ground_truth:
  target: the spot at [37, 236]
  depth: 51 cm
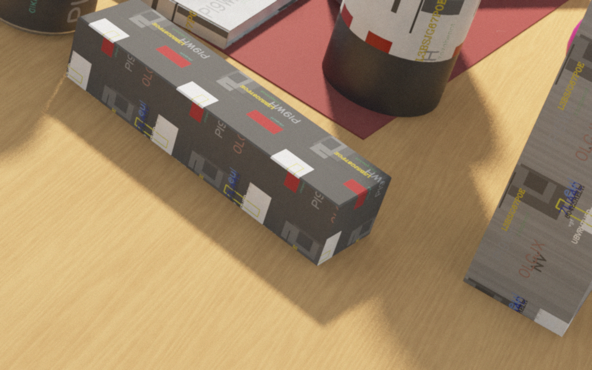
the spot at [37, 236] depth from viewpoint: 51 cm.
